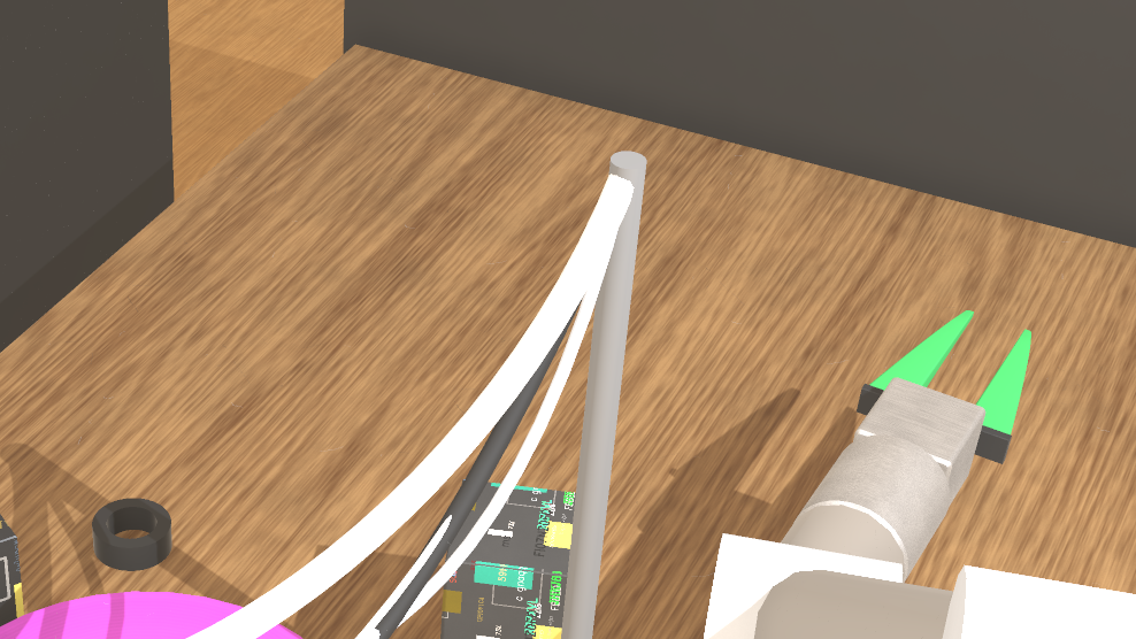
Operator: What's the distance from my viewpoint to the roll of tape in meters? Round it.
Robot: 1.4 metres.
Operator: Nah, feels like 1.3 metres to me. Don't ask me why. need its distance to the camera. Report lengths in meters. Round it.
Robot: 1.4 metres.
